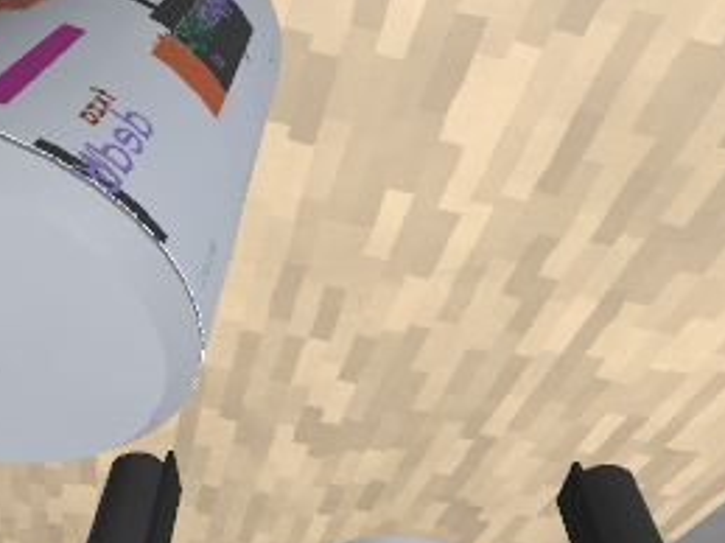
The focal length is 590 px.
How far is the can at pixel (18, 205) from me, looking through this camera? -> 6.3 cm
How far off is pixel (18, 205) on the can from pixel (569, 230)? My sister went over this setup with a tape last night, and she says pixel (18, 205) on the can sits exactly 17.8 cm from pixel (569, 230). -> 17.8 cm
